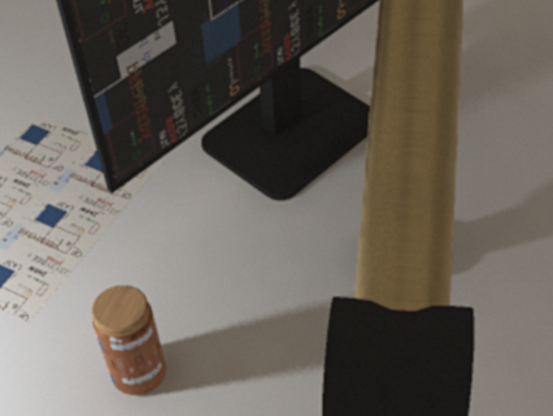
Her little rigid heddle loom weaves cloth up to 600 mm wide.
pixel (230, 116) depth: 1440 mm
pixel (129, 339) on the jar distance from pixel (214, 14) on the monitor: 379 mm
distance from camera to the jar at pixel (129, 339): 1071 mm
